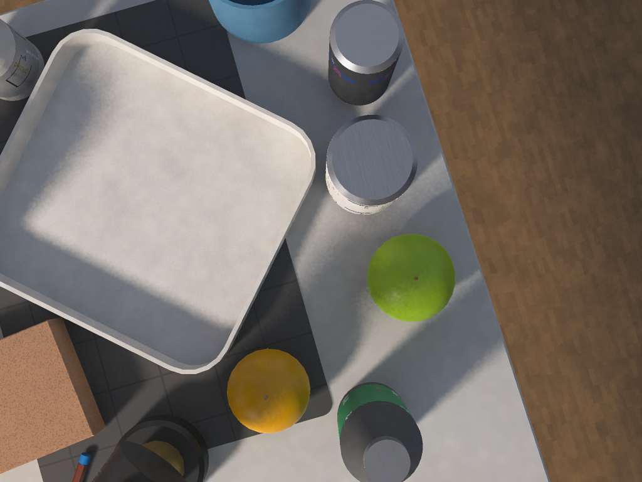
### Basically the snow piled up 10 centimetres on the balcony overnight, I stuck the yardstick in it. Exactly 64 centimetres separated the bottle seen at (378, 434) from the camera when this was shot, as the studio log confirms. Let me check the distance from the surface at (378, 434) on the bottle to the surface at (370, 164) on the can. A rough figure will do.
20 centimetres

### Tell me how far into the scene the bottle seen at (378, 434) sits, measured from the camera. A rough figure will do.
64 centimetres

